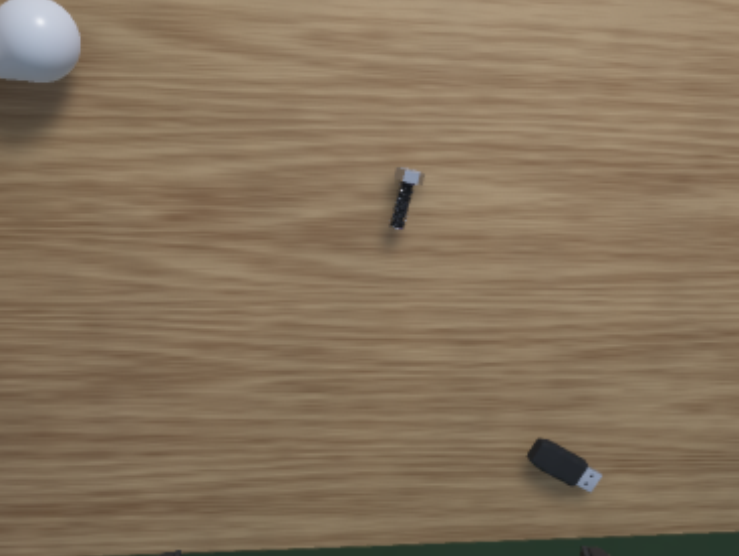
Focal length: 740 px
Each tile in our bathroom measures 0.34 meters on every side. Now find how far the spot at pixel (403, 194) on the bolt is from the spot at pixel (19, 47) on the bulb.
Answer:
0.174 meters
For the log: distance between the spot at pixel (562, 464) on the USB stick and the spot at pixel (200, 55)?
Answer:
0.276 meters
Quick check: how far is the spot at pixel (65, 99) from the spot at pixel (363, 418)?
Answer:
0.21 meters
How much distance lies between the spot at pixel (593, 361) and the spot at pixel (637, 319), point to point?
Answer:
0.032 meters
